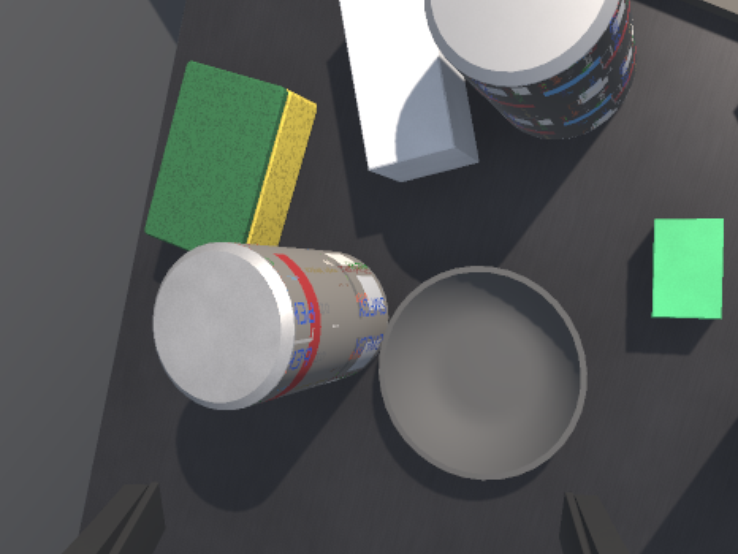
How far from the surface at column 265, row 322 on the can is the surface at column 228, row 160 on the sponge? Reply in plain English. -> About 5.1 inches.
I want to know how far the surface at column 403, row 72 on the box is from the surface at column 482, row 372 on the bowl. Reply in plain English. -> roughly 6.2 inches
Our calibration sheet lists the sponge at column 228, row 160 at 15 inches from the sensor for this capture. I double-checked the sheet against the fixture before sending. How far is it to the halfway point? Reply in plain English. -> Going by the figure you gave, it's 7.5 inches.
